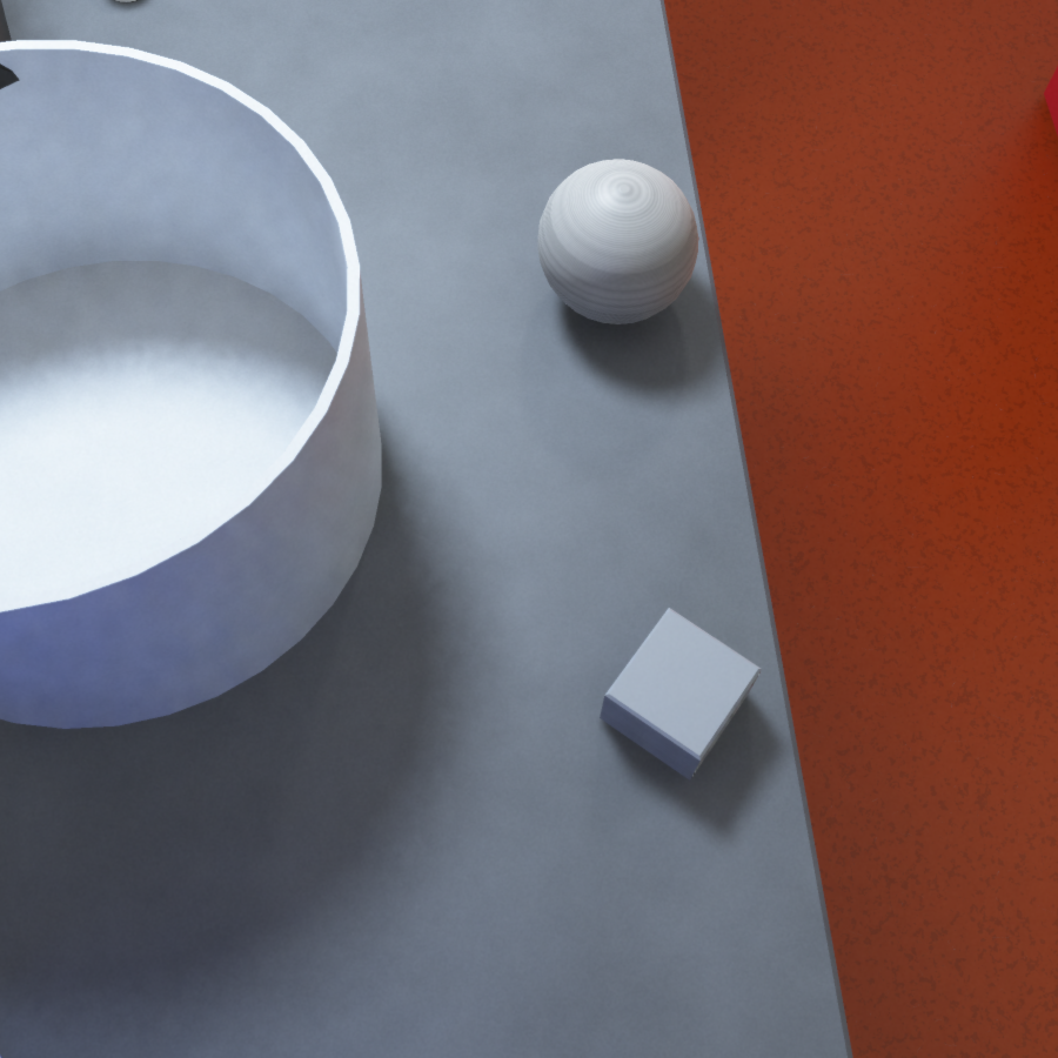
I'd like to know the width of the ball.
5.1 cm
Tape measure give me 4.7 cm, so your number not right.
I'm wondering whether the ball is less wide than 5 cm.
yes
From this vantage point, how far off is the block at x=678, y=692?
33.1 cm
